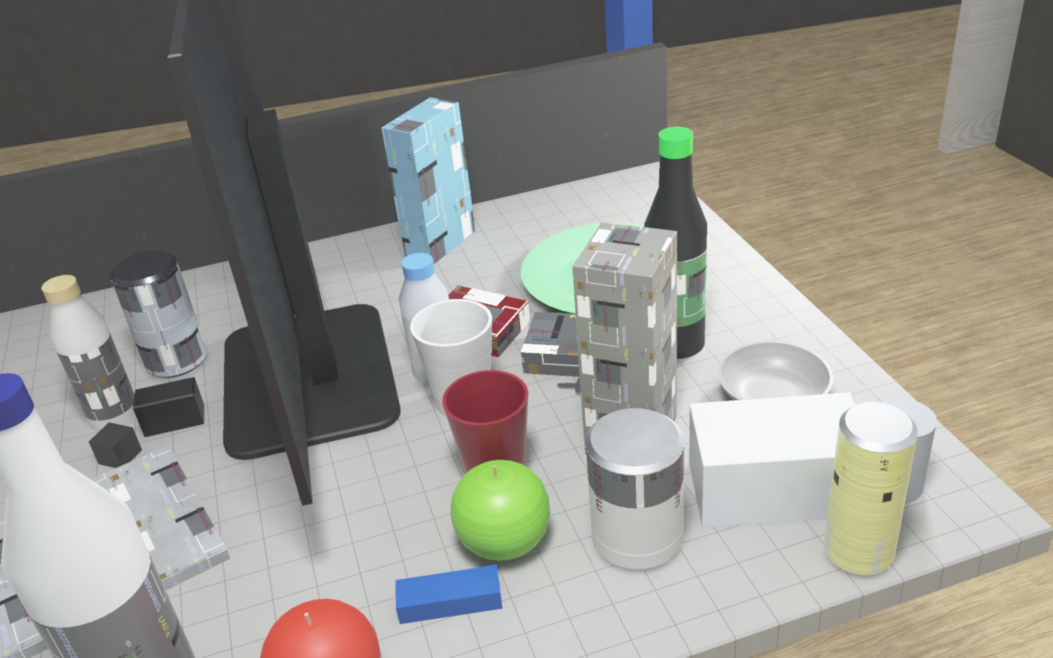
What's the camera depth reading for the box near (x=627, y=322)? 79.3 centimeters.
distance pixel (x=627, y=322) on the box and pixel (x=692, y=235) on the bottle 16.9 centimeters.
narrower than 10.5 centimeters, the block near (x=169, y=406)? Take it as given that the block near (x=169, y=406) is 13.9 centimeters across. No.
